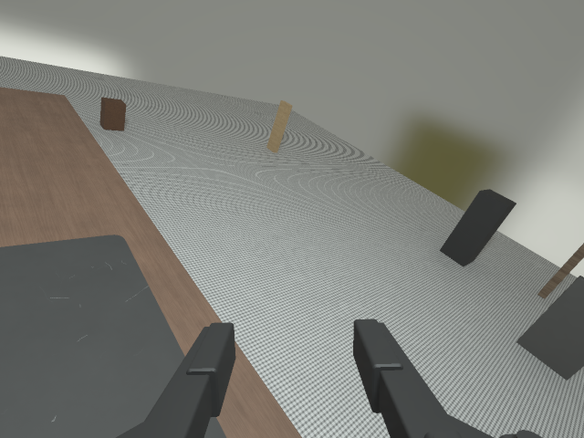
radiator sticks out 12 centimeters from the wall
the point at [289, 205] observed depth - 267 centimeters.
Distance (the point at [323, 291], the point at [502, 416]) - 100 centimeters.
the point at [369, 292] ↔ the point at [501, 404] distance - 82 centimeters.
